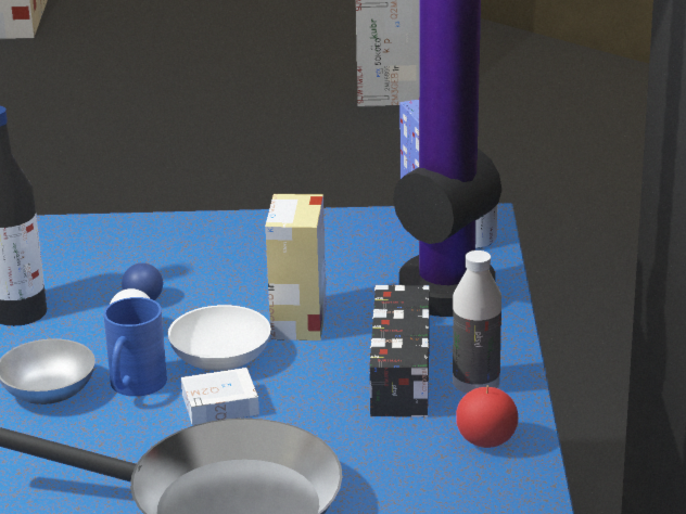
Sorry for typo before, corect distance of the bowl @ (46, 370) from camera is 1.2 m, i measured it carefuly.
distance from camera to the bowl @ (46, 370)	1.2 m.
